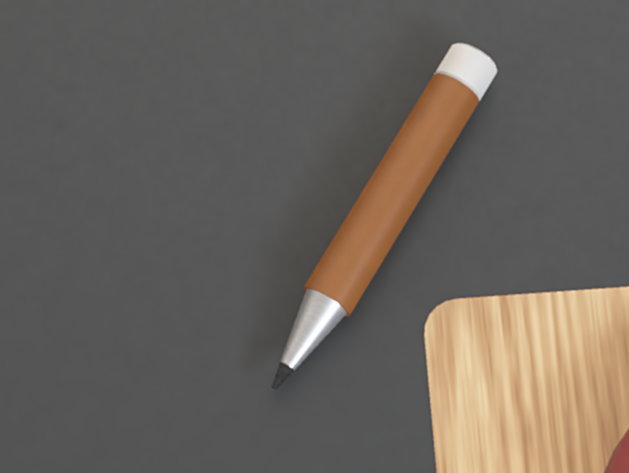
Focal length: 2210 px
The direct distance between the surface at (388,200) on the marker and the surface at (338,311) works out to 1.6in.
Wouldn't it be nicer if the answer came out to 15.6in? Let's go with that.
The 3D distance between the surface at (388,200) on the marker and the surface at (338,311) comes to 1.6in.
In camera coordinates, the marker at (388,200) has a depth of 28in.
